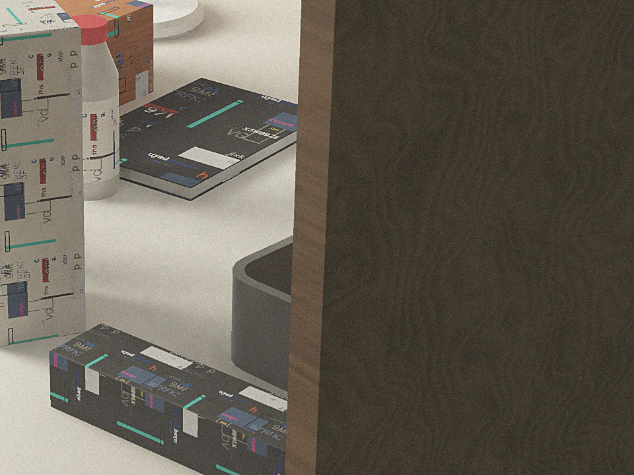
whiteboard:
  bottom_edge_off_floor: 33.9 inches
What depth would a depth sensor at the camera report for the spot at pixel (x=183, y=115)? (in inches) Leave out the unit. 62.9
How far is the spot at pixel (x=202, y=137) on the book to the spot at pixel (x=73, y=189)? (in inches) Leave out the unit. 13.1
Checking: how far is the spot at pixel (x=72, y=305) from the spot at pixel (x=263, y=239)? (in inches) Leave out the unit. 7.8
